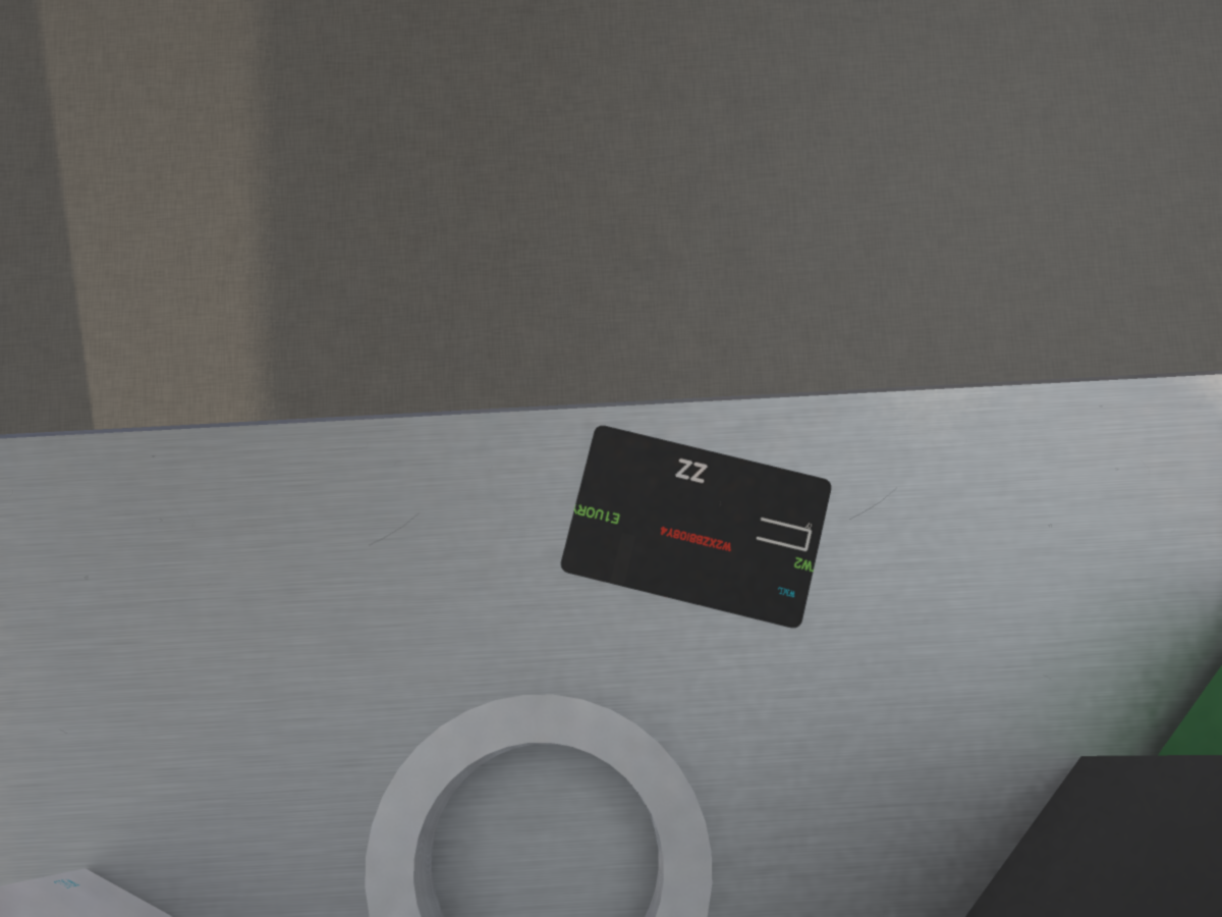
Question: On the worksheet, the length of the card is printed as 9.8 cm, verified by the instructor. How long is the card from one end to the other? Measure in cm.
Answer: 9.8 cm

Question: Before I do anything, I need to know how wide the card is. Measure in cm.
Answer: About 6.2 cm

